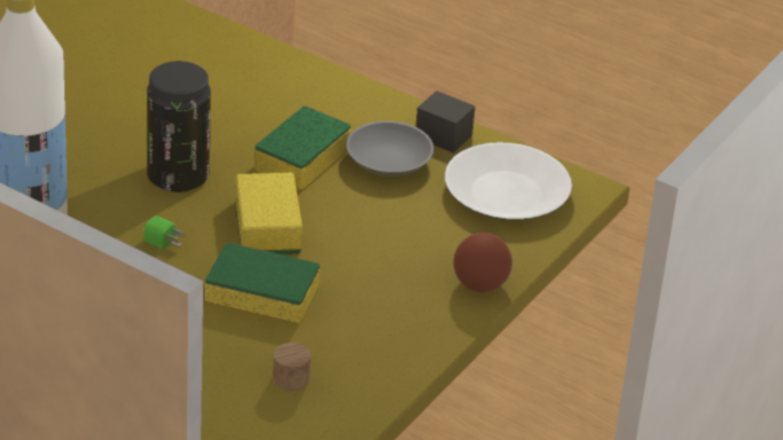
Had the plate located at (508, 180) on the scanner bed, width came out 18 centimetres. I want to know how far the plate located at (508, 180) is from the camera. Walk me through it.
Real size ≈ 18.0 cm (from the question)
Edge pixels: (446, 181), (570, 181)
Size in pixels = 570 - 446 = 124 px
Focal length ≈ 2220 px
Depth = focal length × real size / size in pixels = 2220 × 18.0 / 124 = 322.3 cm
